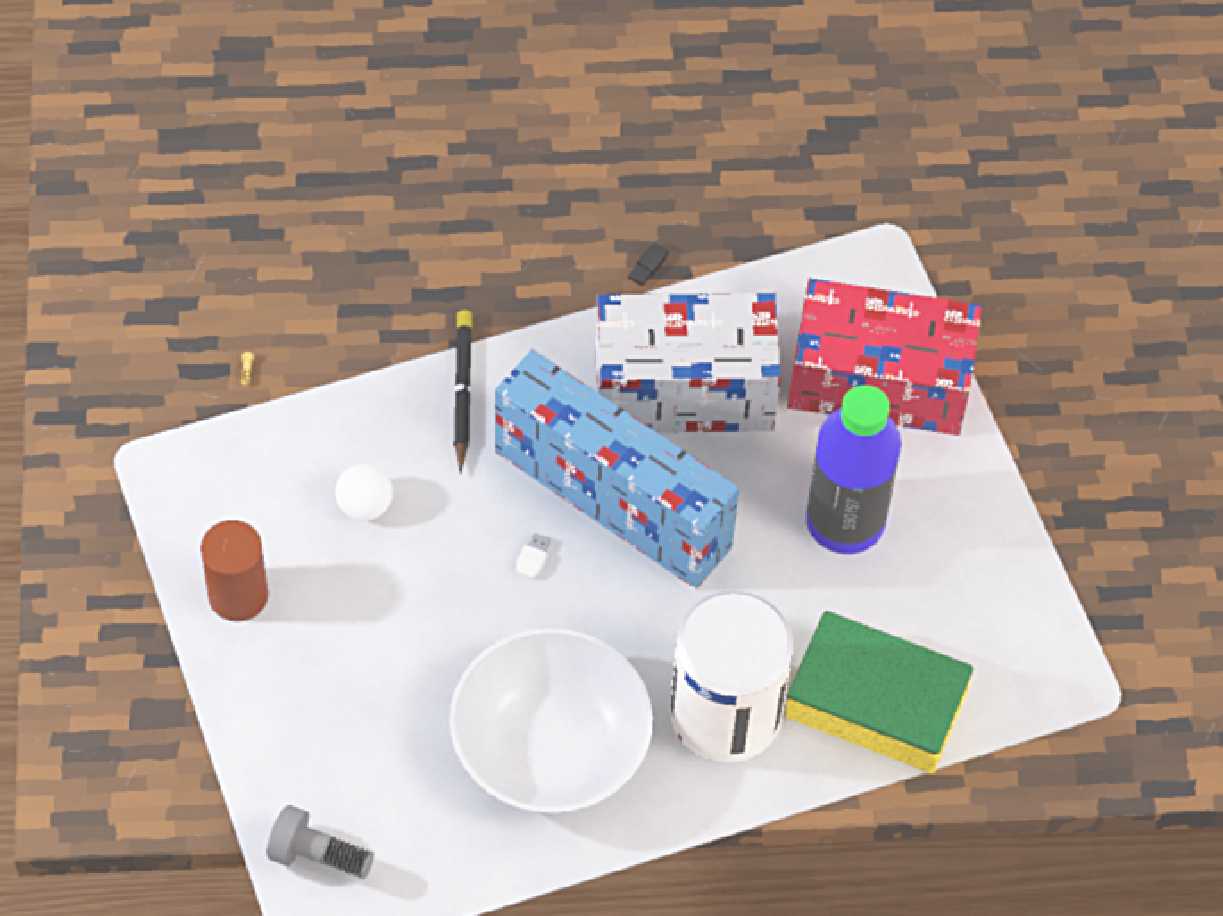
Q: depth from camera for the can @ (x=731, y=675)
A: 2.24 m.
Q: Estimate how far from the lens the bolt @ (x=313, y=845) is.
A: 2.27 m.
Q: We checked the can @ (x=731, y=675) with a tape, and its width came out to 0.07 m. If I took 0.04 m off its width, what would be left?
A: 0.03 m.
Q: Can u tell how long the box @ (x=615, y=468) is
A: 0.18 m.
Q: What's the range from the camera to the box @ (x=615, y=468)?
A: 2.25 m.
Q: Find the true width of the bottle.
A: 0.05 m.
